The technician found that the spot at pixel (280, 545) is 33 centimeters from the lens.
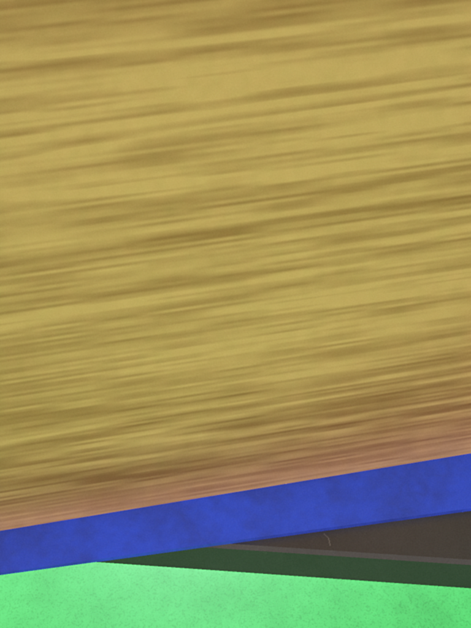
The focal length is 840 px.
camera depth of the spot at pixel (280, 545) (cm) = 33
